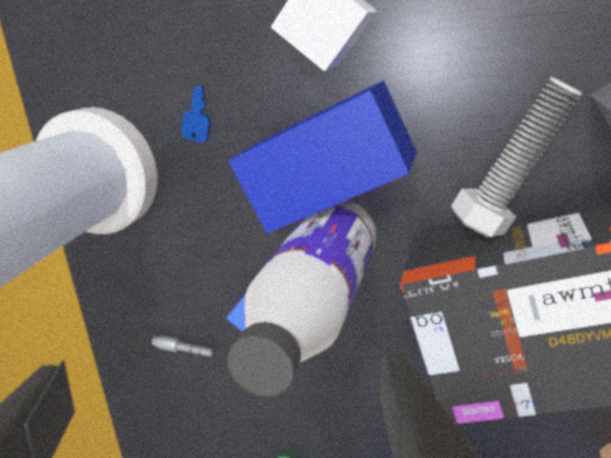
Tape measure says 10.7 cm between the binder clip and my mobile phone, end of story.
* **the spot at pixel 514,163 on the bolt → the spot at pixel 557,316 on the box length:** 8.8 cm.
